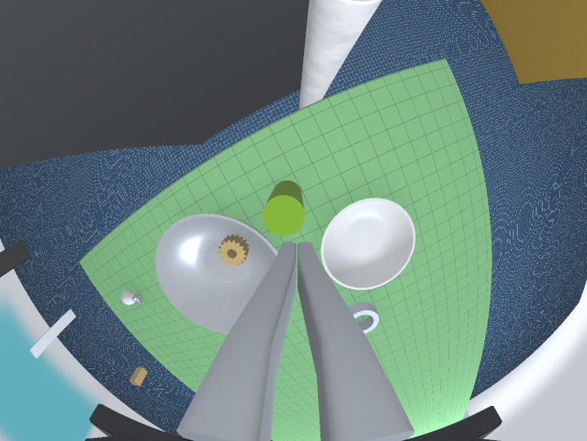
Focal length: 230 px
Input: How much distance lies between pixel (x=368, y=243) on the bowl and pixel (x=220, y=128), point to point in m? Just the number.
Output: 1.026
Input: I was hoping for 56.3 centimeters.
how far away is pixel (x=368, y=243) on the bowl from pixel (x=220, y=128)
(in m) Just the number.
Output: 1.026
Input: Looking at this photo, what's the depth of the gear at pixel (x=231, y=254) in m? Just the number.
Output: 0.256
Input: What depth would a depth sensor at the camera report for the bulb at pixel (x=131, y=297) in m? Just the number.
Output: 0.283
